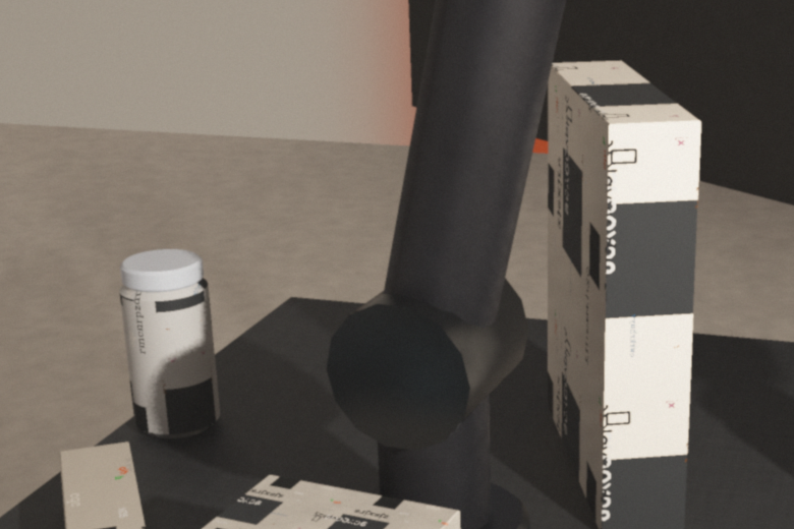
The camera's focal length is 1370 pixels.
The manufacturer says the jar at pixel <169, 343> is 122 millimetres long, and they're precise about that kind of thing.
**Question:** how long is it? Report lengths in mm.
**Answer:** 122 millimetres

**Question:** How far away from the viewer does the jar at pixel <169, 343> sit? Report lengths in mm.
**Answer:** 871 millimetres

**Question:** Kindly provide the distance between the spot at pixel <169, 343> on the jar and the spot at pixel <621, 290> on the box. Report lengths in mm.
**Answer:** 315 millimetres

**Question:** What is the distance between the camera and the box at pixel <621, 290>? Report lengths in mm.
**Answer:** 718 millimetres

